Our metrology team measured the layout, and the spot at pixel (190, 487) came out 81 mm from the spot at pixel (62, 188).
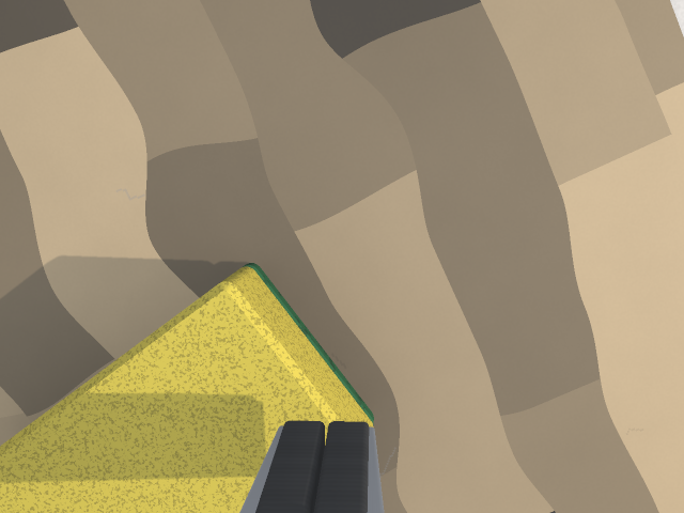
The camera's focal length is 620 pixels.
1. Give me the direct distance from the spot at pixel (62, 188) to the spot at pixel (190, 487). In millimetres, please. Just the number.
81
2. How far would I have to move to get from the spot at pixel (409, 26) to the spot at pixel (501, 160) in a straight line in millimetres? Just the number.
40
